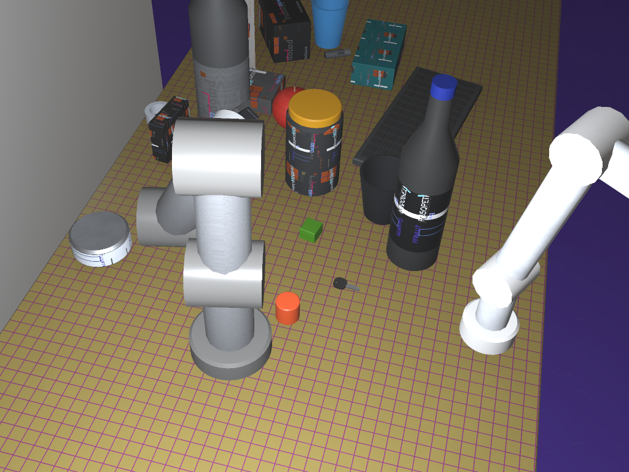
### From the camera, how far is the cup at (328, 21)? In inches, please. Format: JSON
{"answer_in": 56.3}

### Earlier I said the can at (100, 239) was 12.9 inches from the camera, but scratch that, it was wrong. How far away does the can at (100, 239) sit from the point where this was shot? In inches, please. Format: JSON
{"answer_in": 42}

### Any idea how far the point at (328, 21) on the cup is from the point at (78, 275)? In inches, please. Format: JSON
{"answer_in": 27}

